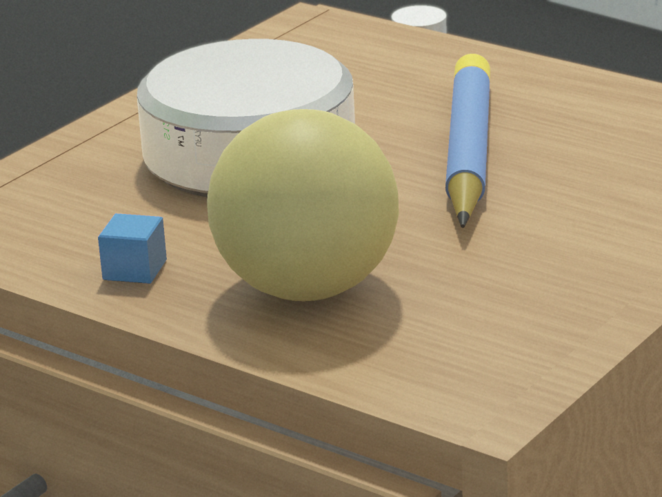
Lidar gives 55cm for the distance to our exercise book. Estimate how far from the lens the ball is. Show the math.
True size ≈ 6.5 cm
Edge pixels: (231, 141), (374, 267)
Size in the image = √((374 − 231)² + (267 − 141)²) = 191 px
Focal length ≈ 2190 px
Depth = focal length × true size ÷ size in the image = 2190 × 6.5 ÷ 191 = 74.5 cm
